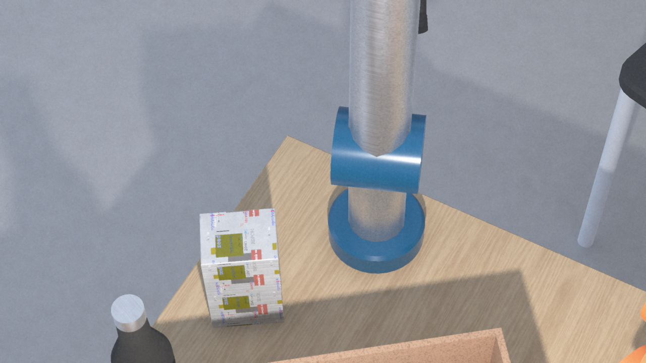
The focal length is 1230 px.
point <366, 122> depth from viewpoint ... 1.218 metres
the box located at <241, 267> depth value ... 1.26 metres
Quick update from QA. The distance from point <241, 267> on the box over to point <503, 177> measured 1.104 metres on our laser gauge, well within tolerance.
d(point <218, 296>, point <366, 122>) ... 0.253 metres
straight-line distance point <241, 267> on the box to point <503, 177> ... 1.104 metres
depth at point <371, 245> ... 1.378 metres
